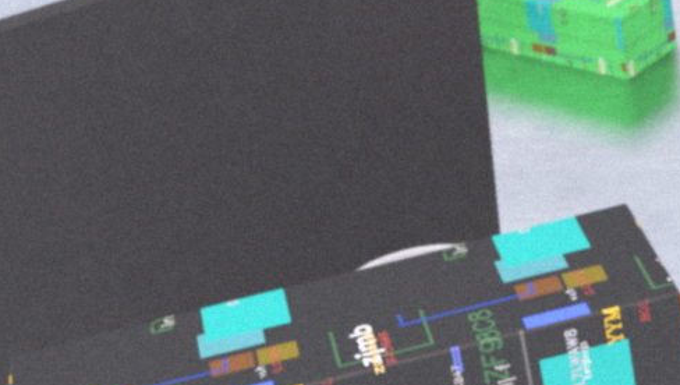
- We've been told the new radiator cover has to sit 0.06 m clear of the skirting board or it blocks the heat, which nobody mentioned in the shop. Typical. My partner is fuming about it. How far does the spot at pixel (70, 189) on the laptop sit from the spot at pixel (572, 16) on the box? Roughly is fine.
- ~0.38 m
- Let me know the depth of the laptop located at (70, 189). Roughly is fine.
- ~0.79 m
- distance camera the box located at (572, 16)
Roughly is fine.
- ~1.07 m
